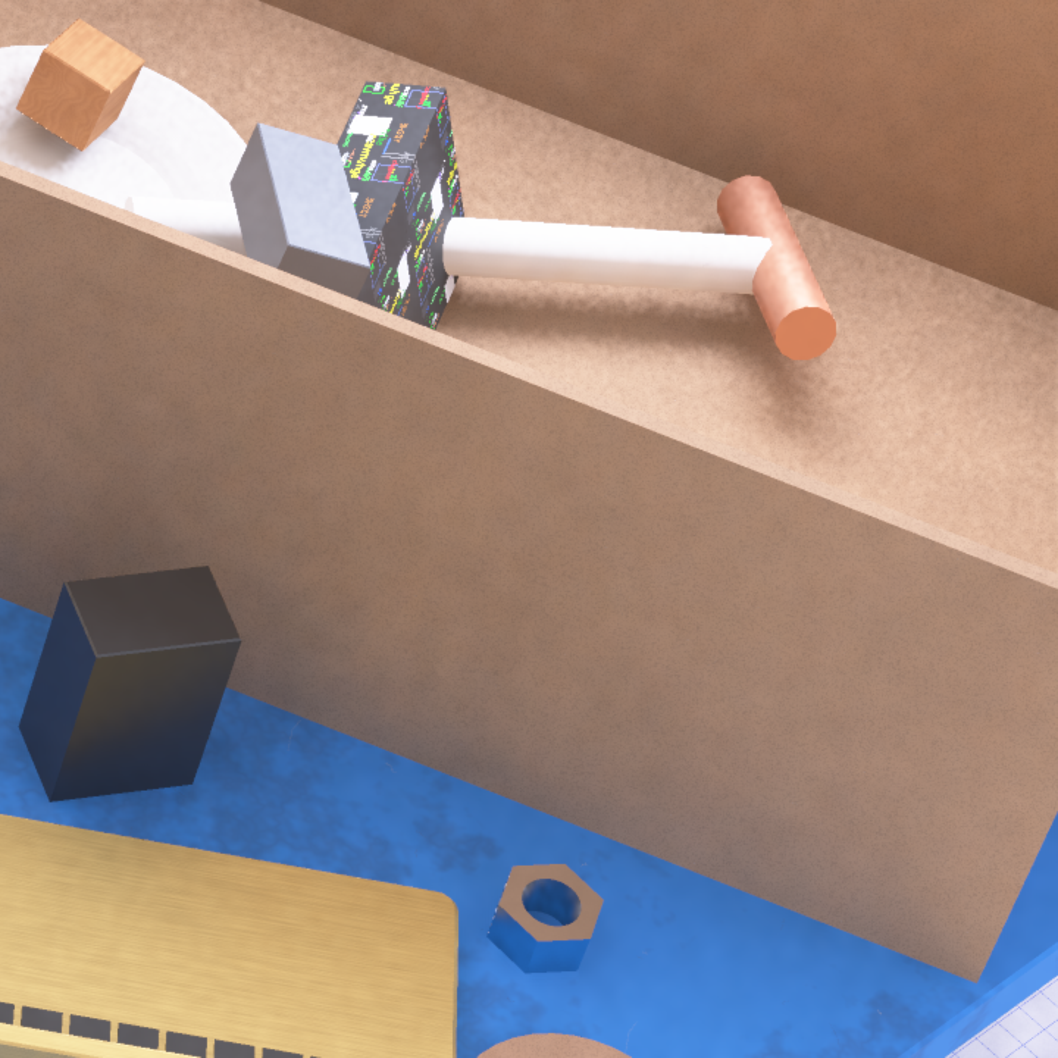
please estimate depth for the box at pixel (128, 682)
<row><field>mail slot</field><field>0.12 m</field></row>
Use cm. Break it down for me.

Physical size ≈ 8.3 cm
Endpoints: (29, 695), (229, 672)
Size in the image = √((229 − 29)² + (695 − 672)²) = 201 px
Focal length ≈ 7670 px
Depth = focal length × physical size ÷ size in the image = 7670 × 8.3 ÷ 201 = 316.7 cm
